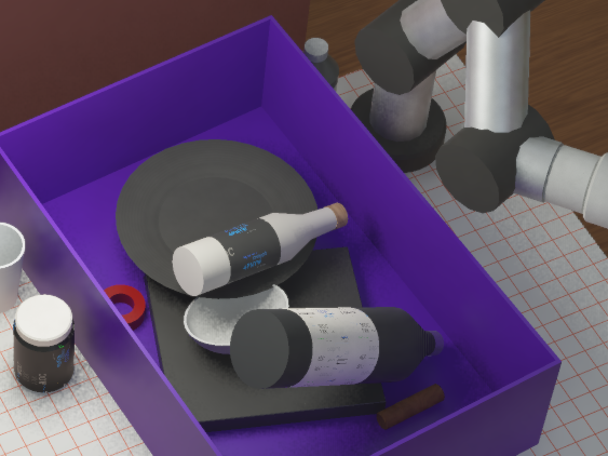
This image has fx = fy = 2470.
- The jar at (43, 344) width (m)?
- 0.07 m
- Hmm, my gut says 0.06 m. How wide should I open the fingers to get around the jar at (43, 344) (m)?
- 0.07 m
